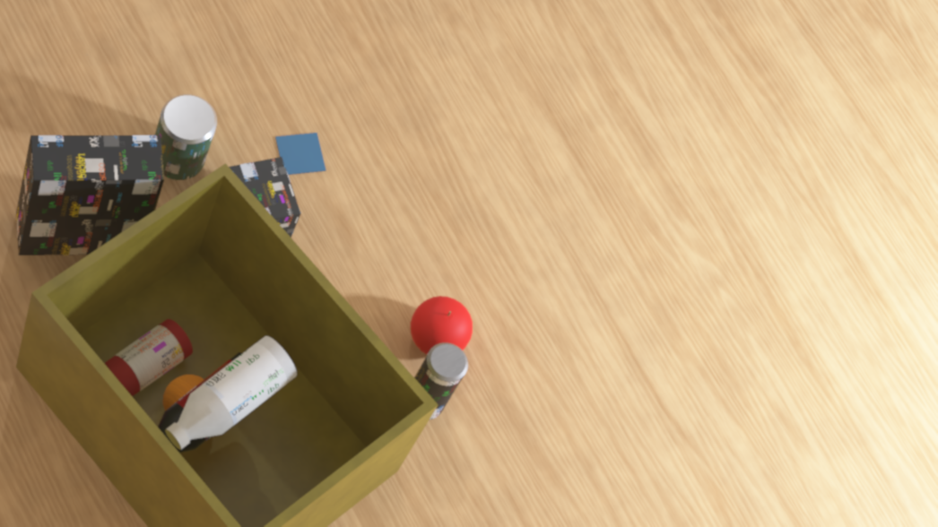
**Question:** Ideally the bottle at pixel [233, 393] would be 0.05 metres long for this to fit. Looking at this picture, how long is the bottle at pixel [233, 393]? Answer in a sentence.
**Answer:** It's about 0.17 metres long.

